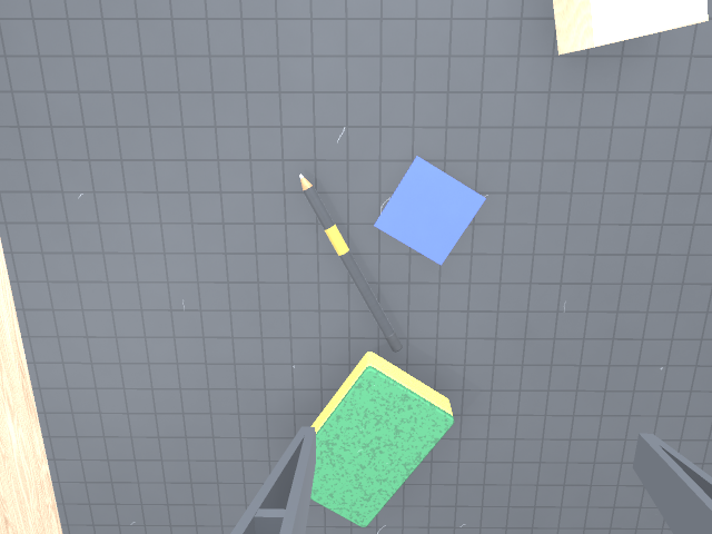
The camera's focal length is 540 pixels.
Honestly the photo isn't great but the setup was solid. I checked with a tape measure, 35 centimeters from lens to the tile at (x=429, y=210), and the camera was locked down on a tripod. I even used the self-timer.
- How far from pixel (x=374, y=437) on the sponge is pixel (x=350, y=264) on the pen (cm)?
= 12.2
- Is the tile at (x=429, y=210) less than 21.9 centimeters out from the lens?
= no
